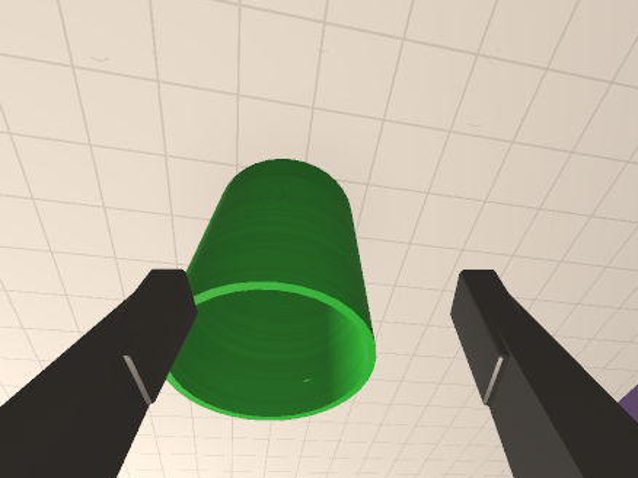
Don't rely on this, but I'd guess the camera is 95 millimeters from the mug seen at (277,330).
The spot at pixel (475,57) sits 153 millimeters from the camera.
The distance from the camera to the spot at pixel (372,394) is 298 millimeters.
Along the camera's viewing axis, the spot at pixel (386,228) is 203 millimeters out.
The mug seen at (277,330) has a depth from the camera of 178 millimeters.
